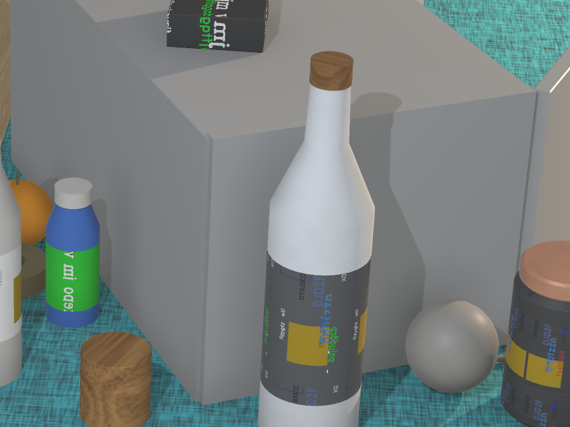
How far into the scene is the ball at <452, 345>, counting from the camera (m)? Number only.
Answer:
1.66
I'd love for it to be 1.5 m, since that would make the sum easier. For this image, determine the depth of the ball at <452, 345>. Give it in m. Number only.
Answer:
1.66
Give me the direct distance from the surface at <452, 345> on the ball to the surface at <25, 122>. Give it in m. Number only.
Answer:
0.51
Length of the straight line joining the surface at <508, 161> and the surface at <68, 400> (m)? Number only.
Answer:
0.39
